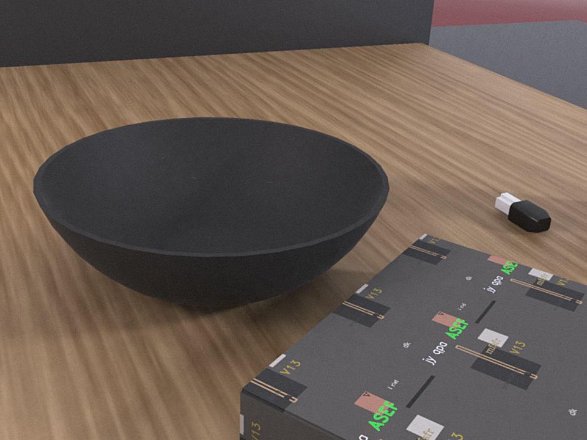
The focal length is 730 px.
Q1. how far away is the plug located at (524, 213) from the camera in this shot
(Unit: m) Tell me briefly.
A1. The depth is 0.442 meters.

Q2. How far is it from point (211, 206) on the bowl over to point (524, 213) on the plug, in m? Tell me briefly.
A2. Approximately 0.191 meters.

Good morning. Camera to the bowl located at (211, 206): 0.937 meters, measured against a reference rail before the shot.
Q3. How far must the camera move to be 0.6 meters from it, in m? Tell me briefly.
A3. That comes to 0.337 meters.

